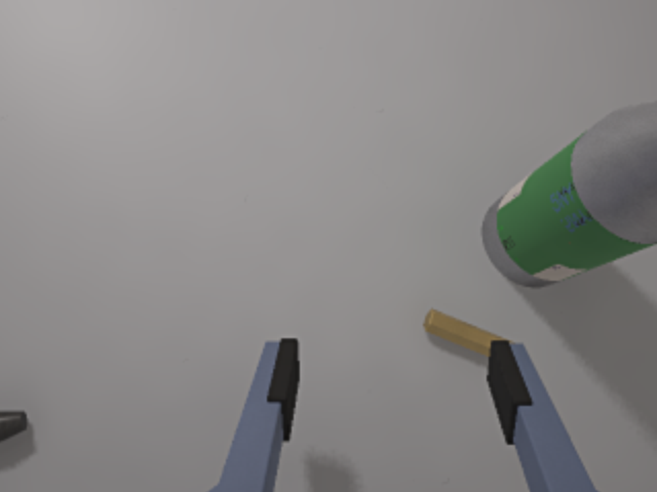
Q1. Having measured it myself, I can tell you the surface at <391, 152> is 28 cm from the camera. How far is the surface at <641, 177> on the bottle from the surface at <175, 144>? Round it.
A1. Straight line: 20 cm.

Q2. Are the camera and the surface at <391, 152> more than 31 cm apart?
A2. no

